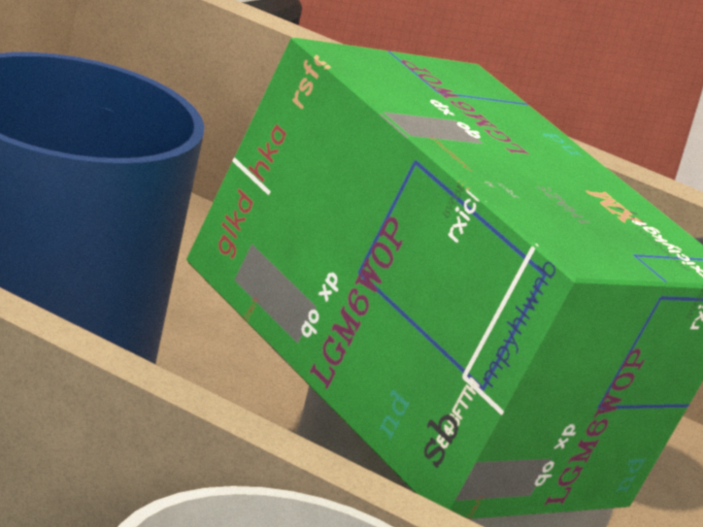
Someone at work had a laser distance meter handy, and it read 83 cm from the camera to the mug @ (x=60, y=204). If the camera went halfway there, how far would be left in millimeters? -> 415 mm
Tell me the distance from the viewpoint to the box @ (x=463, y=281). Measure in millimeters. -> 732 mm
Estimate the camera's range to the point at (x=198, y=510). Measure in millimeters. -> 657 mm
